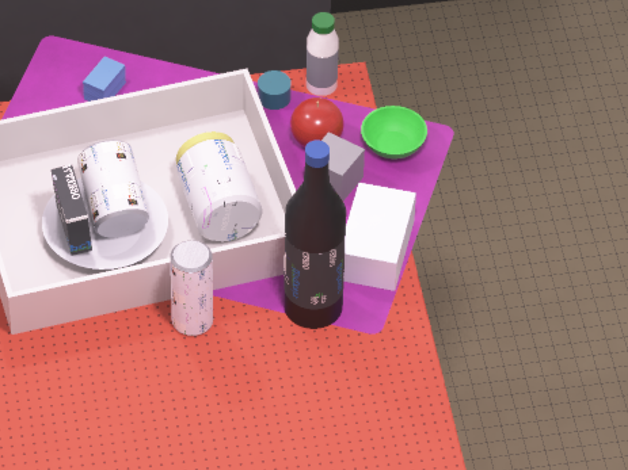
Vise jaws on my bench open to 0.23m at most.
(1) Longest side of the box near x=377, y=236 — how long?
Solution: 0.13m.
